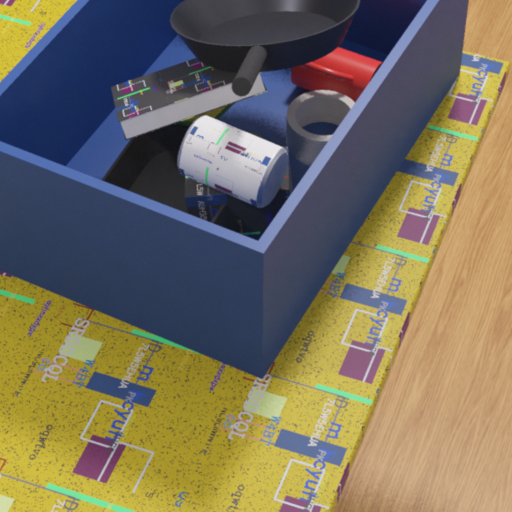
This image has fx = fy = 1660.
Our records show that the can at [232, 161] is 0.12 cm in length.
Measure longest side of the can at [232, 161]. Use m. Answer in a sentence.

That 0.12 cm doesn't fit this picture. I'd estimate 0.12 m.

